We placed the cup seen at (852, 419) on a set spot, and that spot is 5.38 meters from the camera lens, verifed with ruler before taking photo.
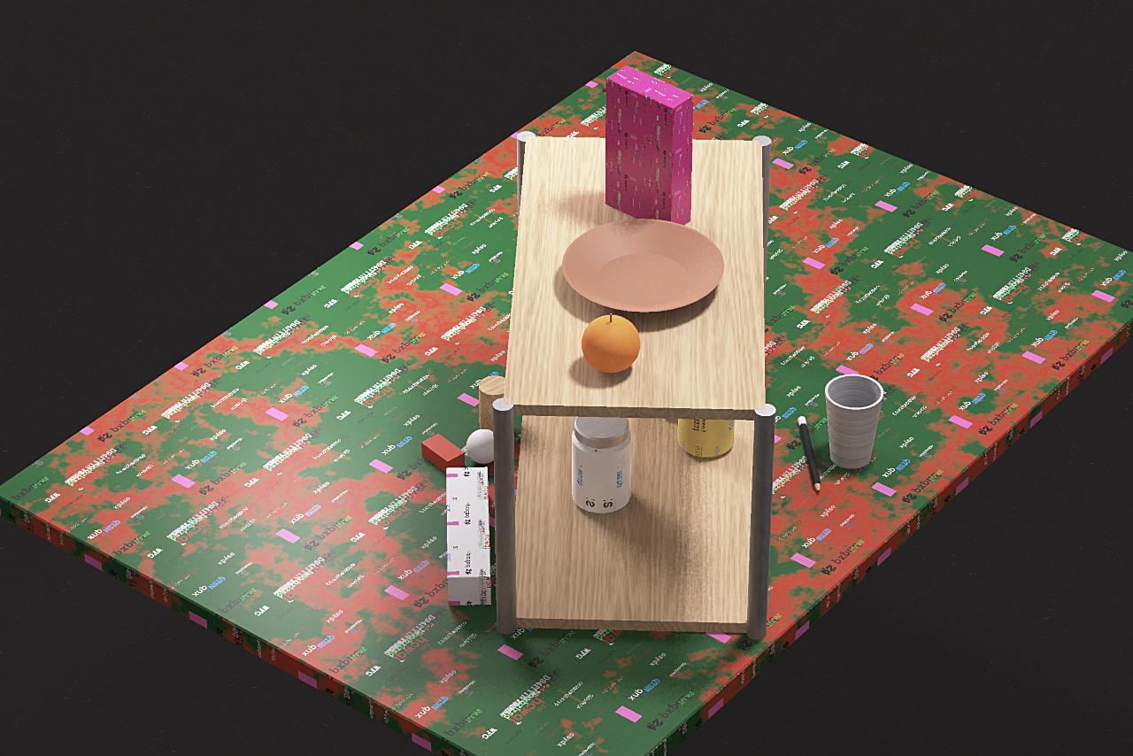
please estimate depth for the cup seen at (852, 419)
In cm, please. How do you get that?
Distance from the camera ≈ 538.0 cm (from the question)
So the depth is 538.0 cm.
